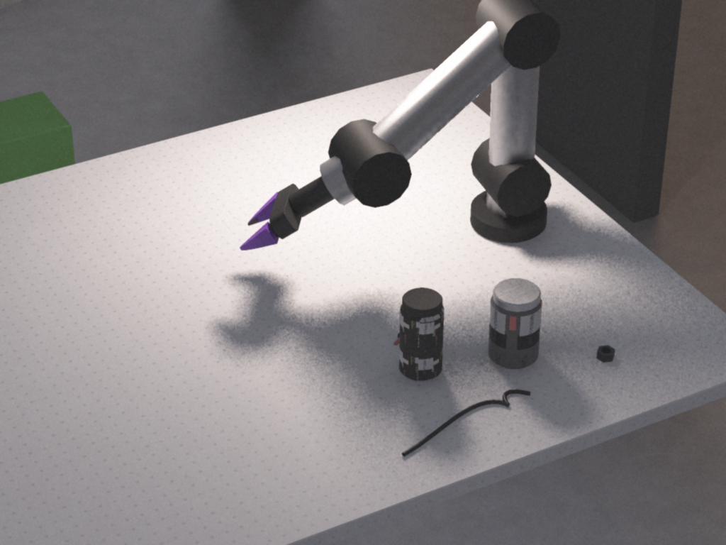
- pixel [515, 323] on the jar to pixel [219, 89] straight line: 9 feet
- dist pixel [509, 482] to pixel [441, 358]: 4 feet
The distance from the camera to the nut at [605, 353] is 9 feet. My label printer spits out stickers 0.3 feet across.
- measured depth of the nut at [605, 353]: 9 feet
